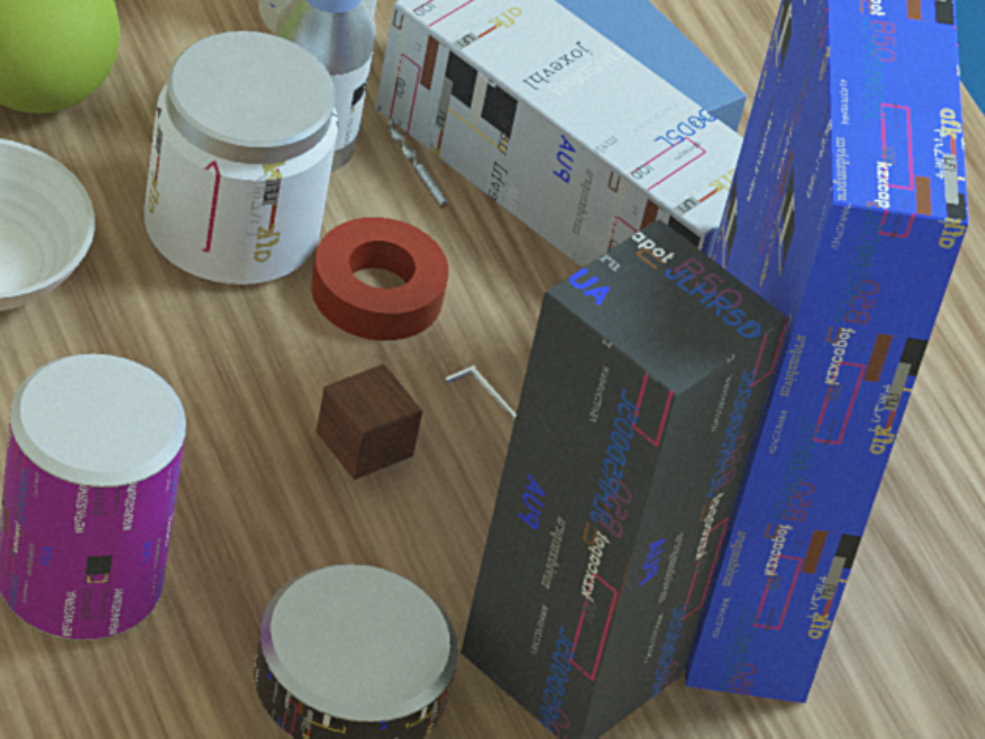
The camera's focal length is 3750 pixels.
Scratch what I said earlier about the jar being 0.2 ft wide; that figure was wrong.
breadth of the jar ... 0.3 ft.
